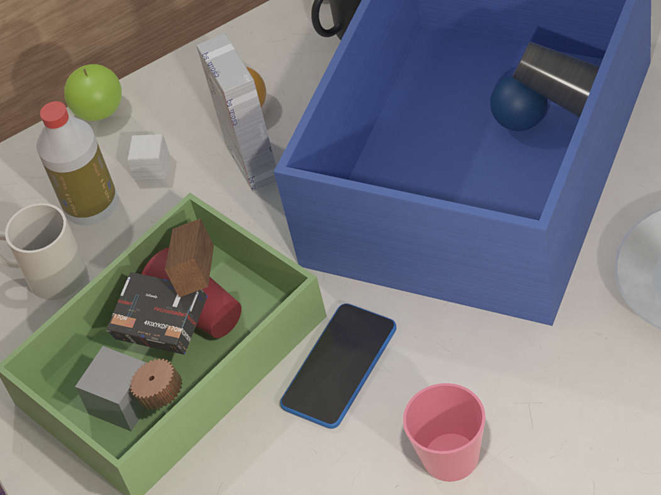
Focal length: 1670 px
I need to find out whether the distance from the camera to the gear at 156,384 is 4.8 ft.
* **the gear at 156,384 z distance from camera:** 5.7 ft
